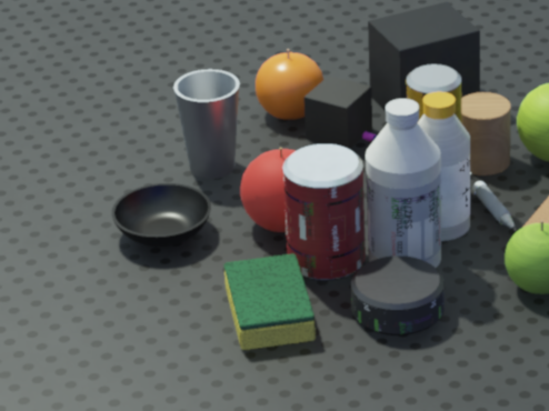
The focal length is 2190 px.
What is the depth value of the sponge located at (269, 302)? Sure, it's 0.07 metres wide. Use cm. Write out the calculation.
Actual size ≈ 7.0 cm (your figure)
Edges: (230, 306), (307, 296)
Size in pixels = √((307 - 230)² + (306 - 296)²) = 78 px
Depth = focal length · actual size / size in pixels = 2190 · 7.0 / 78 = 196.5 cm
